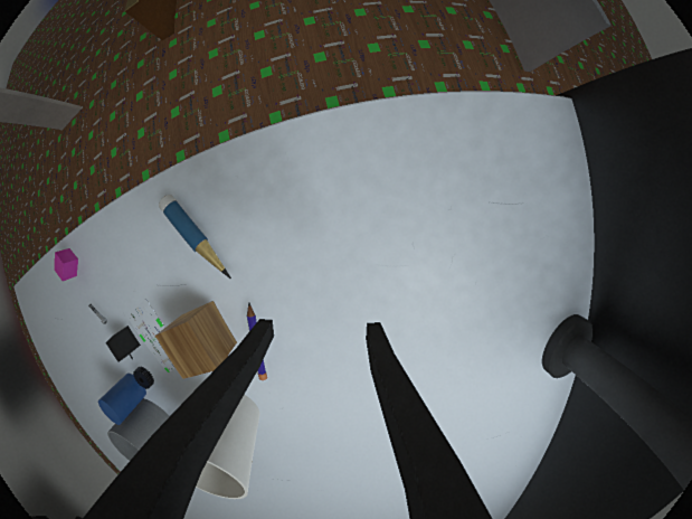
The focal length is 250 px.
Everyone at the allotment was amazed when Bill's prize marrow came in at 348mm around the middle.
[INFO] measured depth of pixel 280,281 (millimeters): 218
